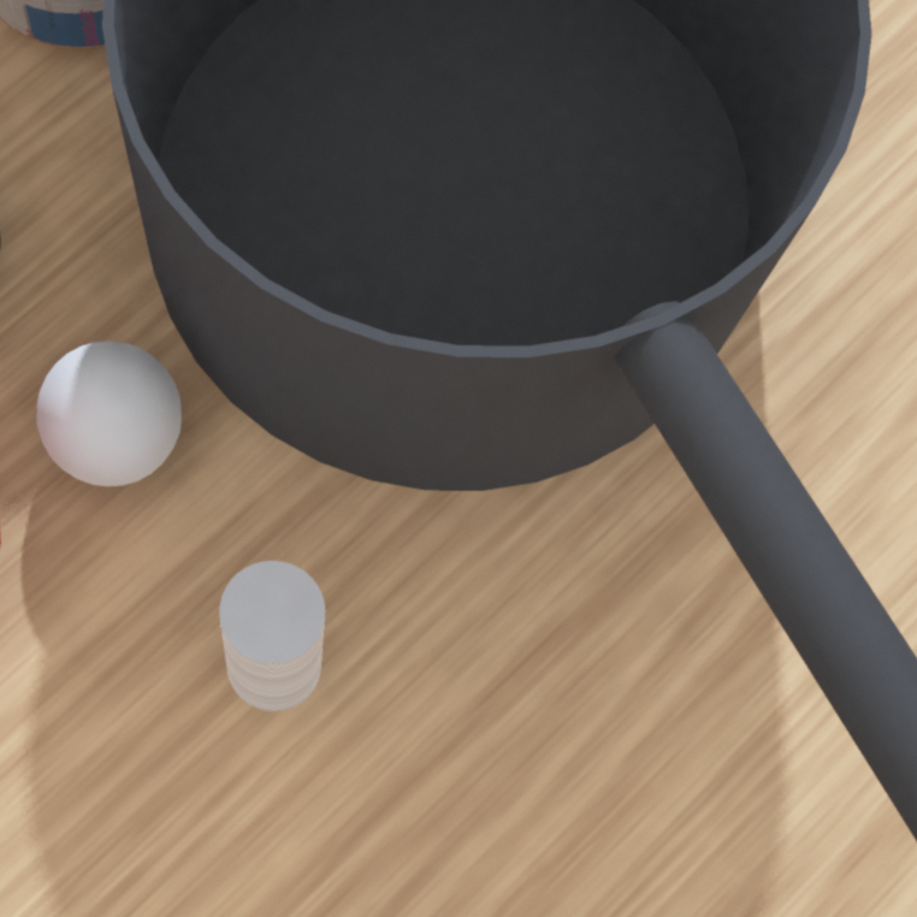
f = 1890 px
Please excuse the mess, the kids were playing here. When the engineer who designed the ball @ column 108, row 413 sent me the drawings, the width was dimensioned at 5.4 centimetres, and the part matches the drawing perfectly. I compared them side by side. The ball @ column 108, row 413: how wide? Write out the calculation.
True size ~ 5.4 cm (your figure)
No estimate is needed, so the answer is 5.4 cm.
